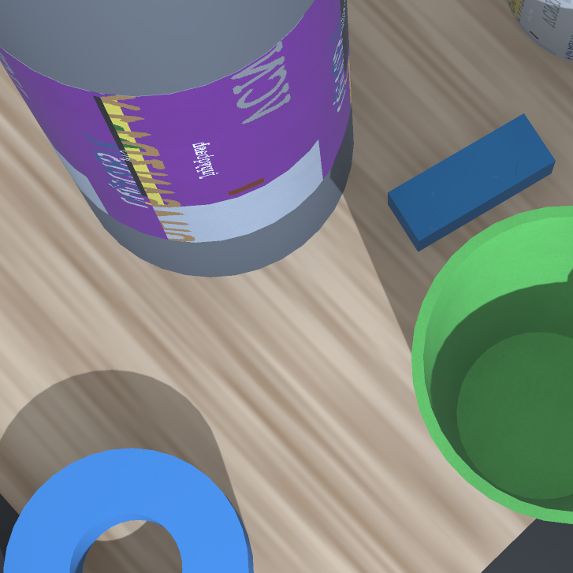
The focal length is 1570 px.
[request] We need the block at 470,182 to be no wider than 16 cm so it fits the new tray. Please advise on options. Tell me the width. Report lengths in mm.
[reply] 20
